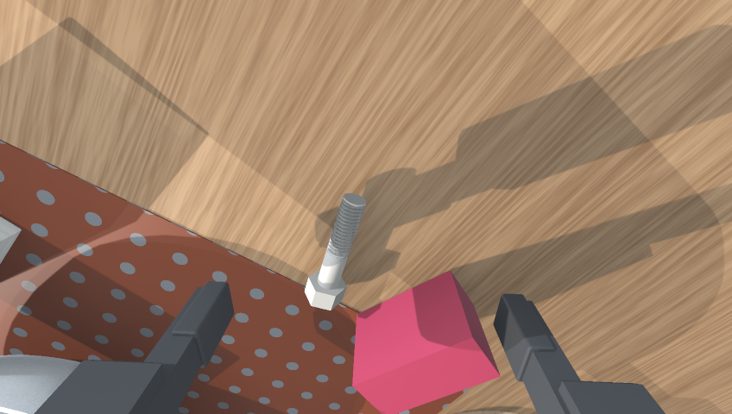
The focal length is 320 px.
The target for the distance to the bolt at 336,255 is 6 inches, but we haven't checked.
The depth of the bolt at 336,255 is 4 inches.
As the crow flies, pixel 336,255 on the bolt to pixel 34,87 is 4 inches.
